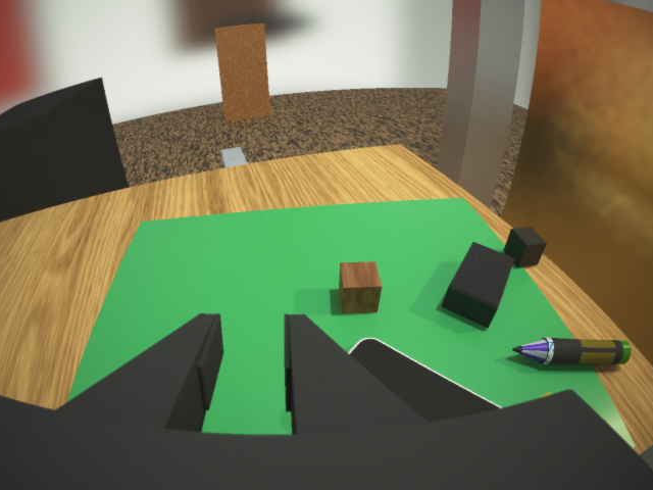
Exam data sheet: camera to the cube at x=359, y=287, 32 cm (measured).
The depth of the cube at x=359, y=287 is 32 cm.
